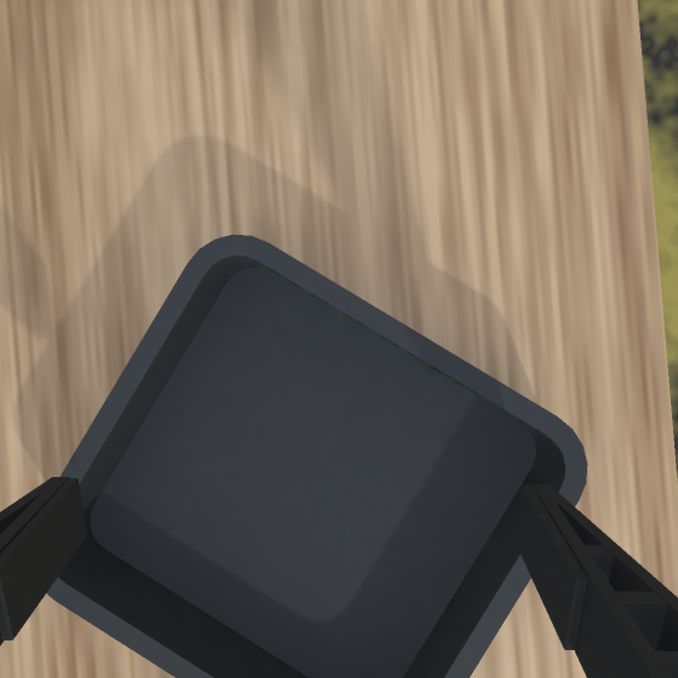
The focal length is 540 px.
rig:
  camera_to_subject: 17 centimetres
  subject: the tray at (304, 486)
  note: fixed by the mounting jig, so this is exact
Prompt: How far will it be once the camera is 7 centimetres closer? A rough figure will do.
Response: 10 centimetres

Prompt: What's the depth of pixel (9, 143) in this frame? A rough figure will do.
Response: 18 centimetres

